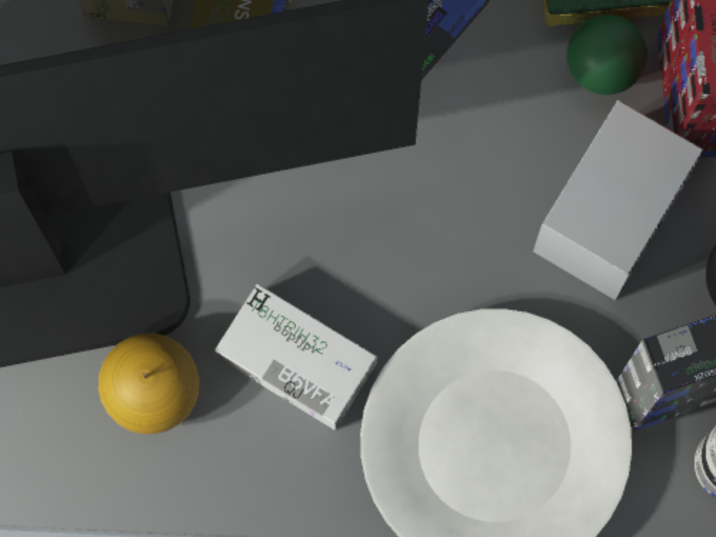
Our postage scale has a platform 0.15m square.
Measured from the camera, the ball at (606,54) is 1.87m away.
